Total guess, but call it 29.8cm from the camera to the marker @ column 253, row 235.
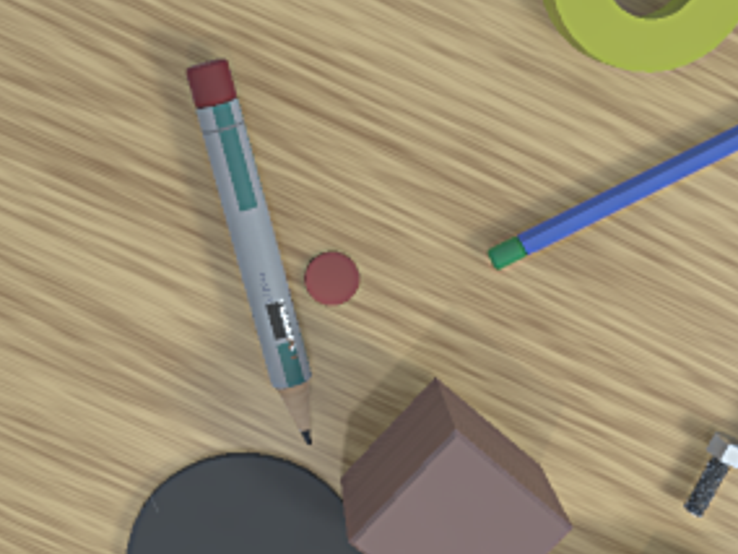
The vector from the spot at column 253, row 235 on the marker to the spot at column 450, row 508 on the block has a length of 11.3cm.
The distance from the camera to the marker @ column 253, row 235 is 41.2cm.
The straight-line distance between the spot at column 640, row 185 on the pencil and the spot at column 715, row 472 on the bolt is 11.2cm.
